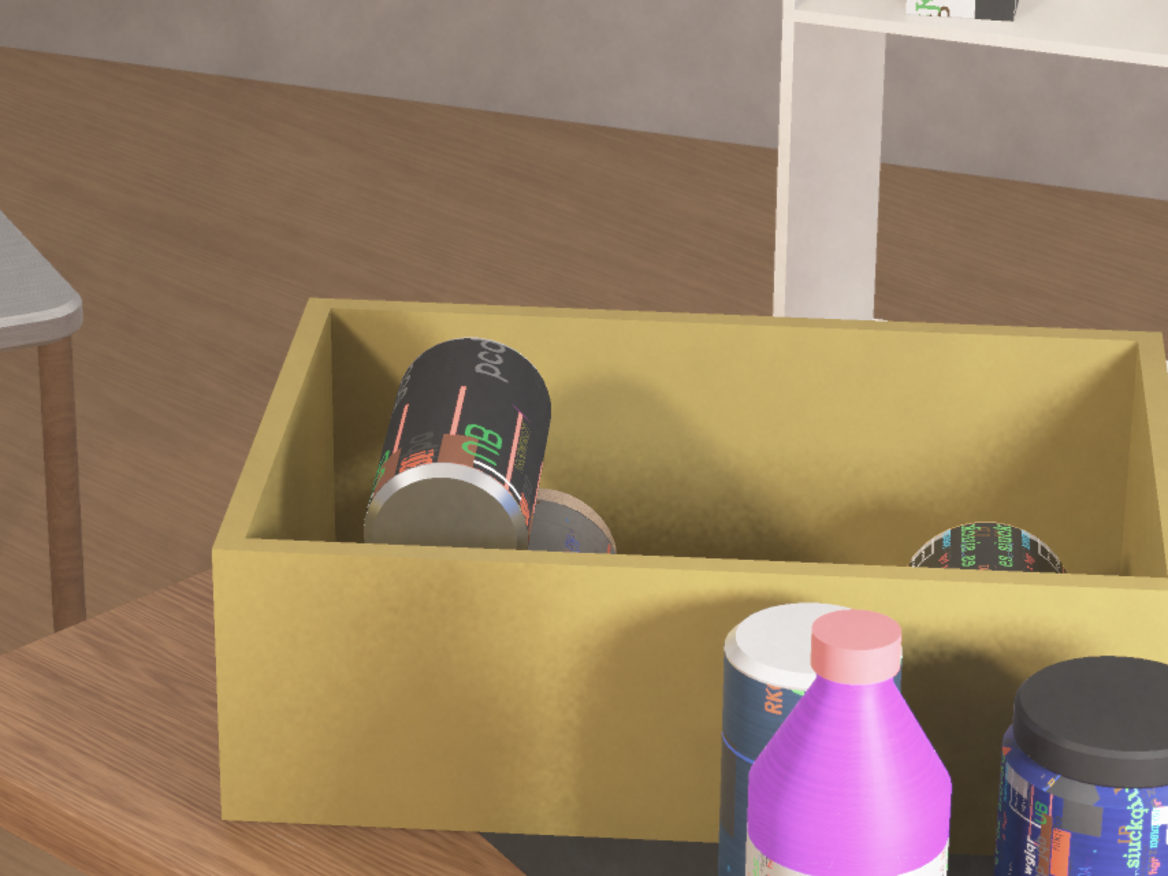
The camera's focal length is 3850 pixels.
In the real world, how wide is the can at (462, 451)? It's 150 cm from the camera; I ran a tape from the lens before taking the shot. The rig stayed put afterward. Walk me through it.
Depth ≈ 150.0 cm (your figure)
Edges: (387, 433), (541, 461)
Apparent size = √((541 - 387)² + (461 - 433)²) = 157 px
True size = depth · apparent size / focal length = 150.0 · 157 / 3850 = 6.1 cm
